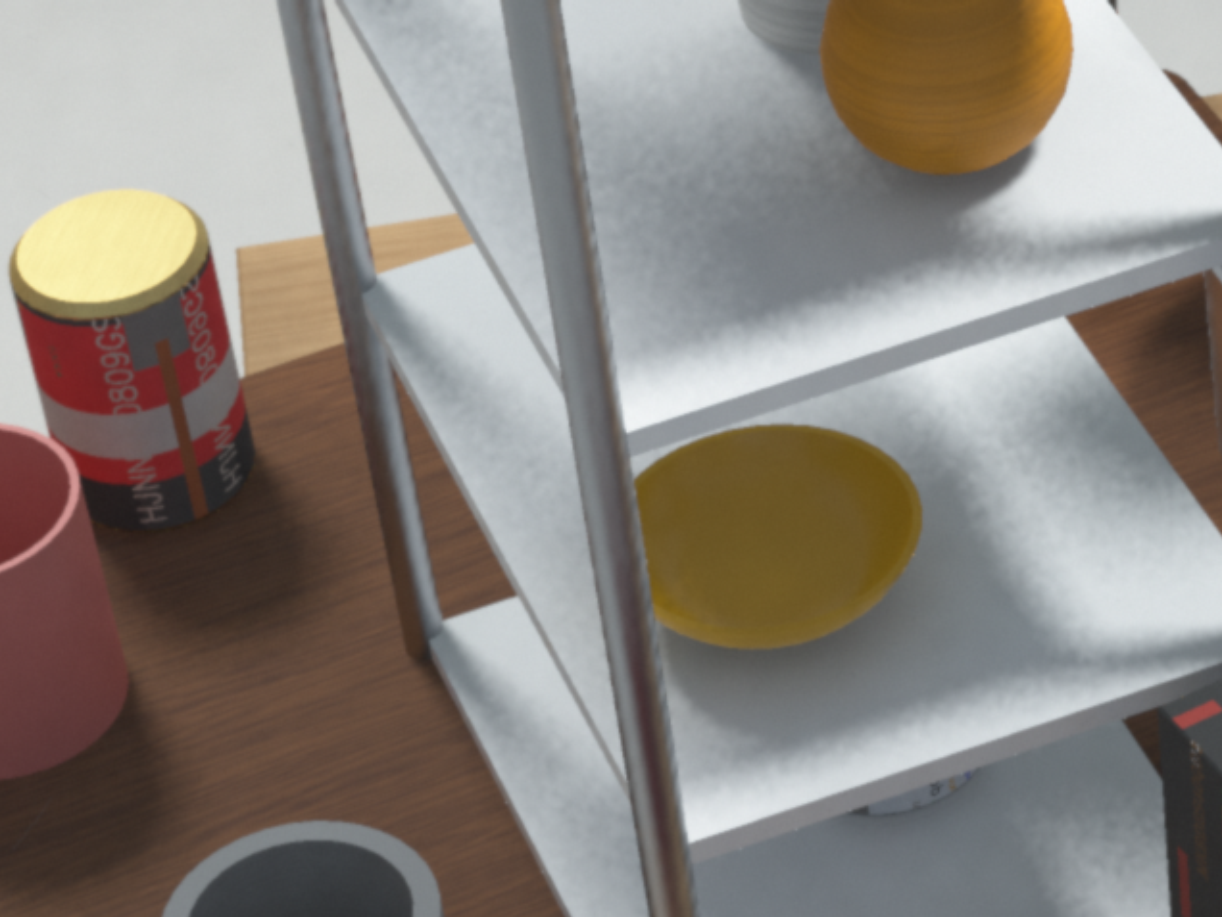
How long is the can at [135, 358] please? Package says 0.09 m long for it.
0.09 m
